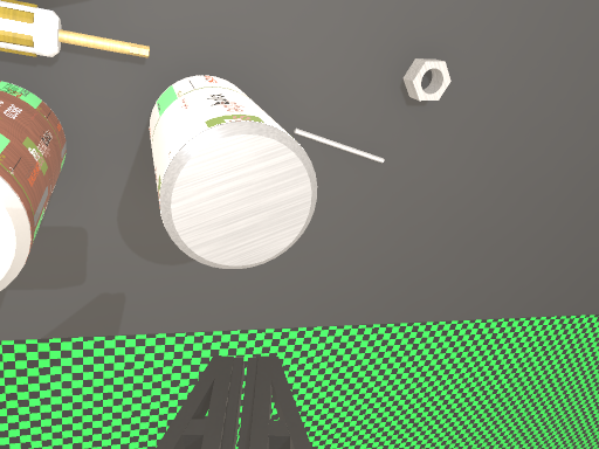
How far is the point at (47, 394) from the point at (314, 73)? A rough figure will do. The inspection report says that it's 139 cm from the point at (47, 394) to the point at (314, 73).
The stated value is 139 cm.

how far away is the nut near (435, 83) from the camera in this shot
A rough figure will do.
It's 41 cm away.

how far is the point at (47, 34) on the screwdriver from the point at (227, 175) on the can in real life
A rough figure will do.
Straight line: 16 cm.

